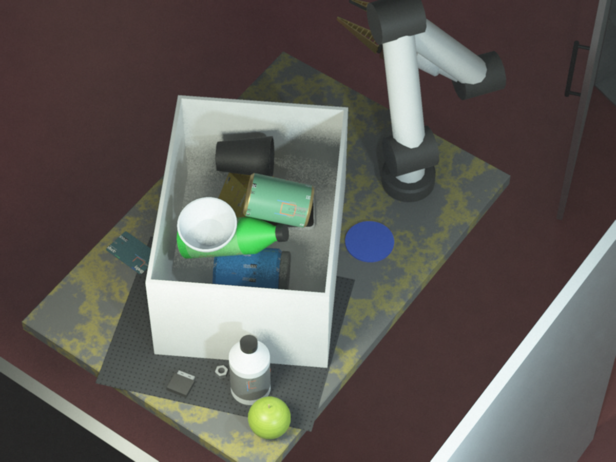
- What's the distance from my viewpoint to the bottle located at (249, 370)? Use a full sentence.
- The camera sees the bottle located at (249, 370) at a depth of 2.95 meters.
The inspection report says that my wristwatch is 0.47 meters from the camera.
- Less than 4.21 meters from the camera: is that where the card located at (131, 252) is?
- Yes
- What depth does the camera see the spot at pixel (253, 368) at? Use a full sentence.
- The range from the camera to the spot at pixel (253, 368) is 2.95 meters.
